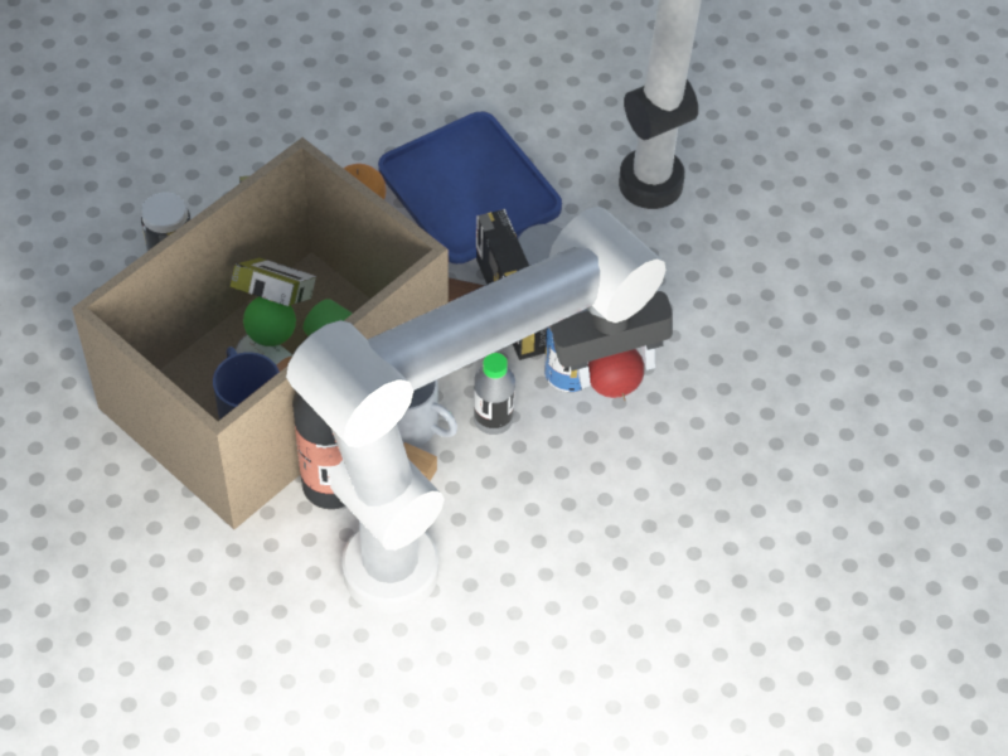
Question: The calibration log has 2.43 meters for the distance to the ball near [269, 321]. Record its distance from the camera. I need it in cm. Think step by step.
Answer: Distance: about 243.0 cm (from the question)
No estimate is needed, so the answer is 243.0 cm.
